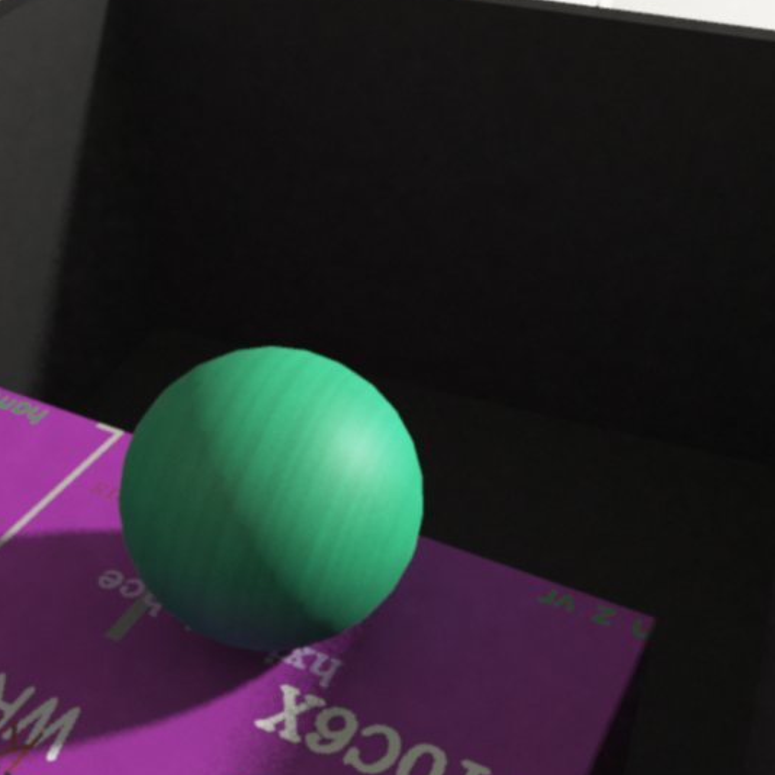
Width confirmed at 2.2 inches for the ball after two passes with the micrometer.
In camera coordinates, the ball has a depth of 8.5 inches.
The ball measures 2.2 inches across.
